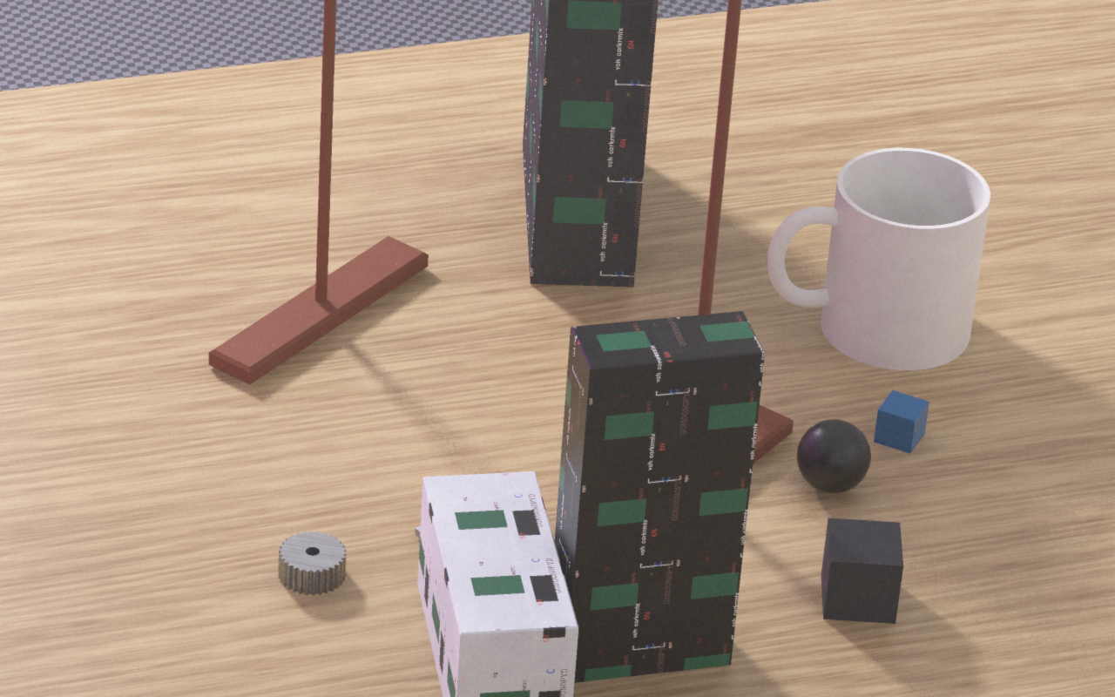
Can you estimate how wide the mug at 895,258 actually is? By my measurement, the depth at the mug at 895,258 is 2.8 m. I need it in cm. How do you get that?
Distance from the camera = 280.0 cm, as given
Edge pixels: (771, 239), (979, 269)
Apparent size = sqrt((979 - 771)**2 + (269 - 239)**2) = 210 px
Focal length ~ 3850 px
True size = distance from the camera * apparent size / focal length = 280.0 * 210 / 3850 = 15.3 cm
